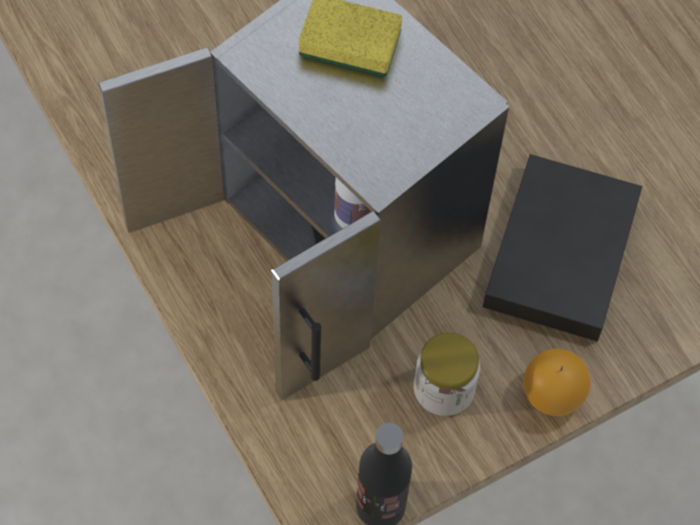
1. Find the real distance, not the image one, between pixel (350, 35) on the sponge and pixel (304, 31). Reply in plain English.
Close to 0.05 m.
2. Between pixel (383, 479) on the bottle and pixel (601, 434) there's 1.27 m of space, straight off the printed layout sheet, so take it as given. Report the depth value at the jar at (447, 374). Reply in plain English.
That's 2.08 m.
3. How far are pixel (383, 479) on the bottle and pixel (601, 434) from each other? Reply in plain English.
Using the given value, 1.27 m.
